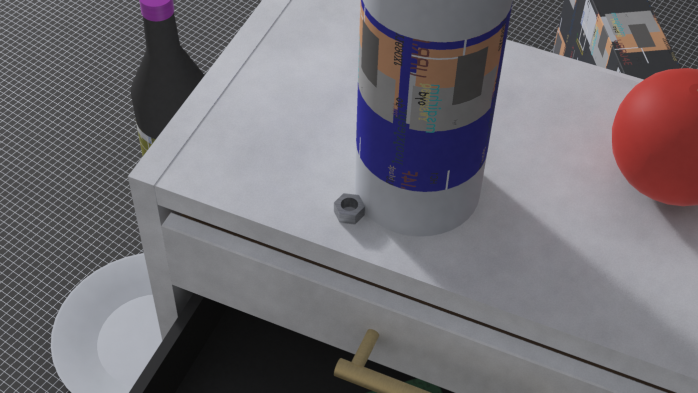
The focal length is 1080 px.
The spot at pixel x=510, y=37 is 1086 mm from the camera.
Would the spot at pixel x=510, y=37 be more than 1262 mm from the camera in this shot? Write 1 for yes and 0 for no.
0
